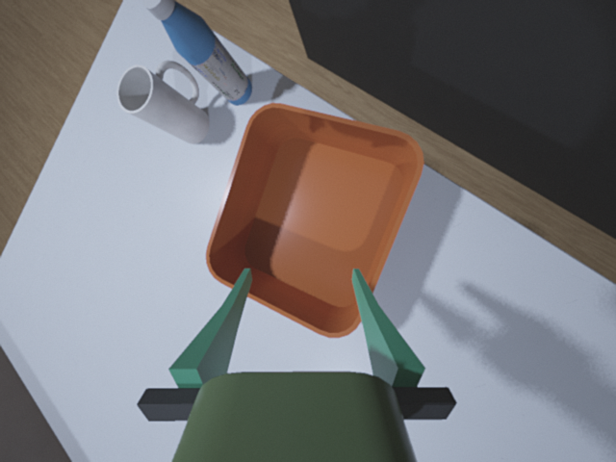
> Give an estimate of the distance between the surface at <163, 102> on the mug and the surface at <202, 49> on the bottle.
Approximately 9.5cm.
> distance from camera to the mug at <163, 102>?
Approximately 30.4cm.
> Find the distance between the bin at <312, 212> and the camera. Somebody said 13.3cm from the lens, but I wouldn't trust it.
Approximately 33.5cm.
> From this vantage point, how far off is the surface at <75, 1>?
Approximately 142cm.
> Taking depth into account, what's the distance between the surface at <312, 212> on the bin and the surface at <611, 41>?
Approximately 55.6cm.
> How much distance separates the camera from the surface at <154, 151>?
Approximately 42.5cm.
